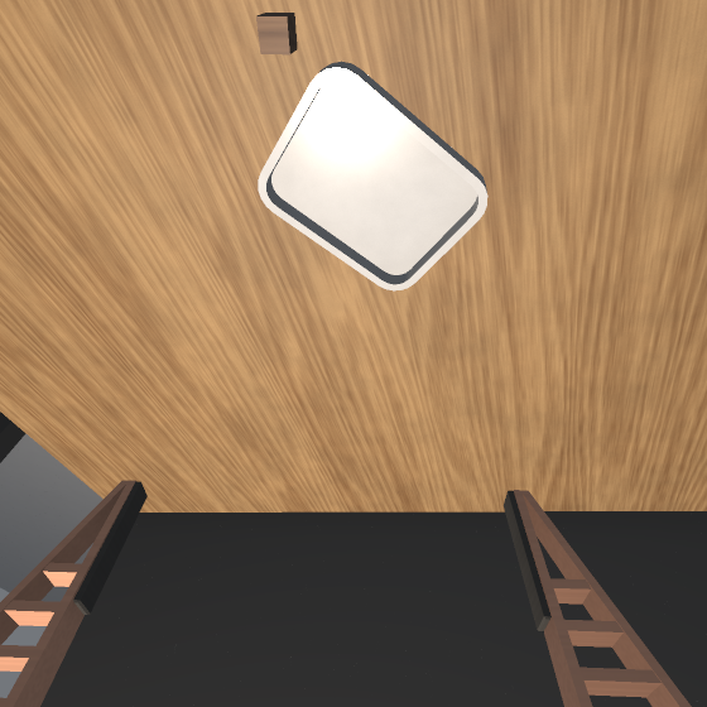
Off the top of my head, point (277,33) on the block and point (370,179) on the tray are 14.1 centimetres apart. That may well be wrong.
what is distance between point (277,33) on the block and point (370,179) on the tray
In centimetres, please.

10.7

